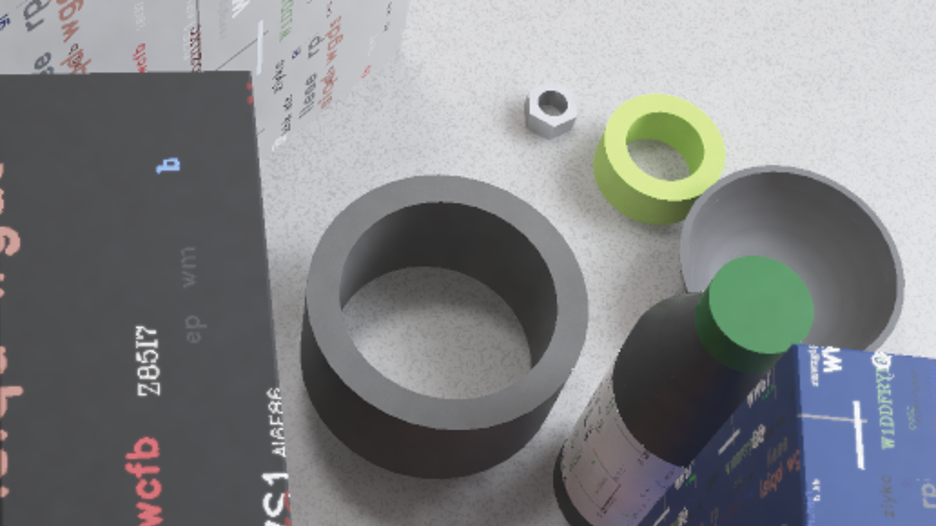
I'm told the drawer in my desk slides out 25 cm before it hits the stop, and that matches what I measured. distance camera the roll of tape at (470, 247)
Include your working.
Real span ≈ 9.5 cm
Edge pixels: (310, 262), (560, 387)
Span in pixels = √((560 - 310)² + (387 - 262)²) = 280 px
Focal length ≈ 1410 px
Distance = focal length × real span / span in pixels = 1410 × 9.5 / 280 = 47.8 cm
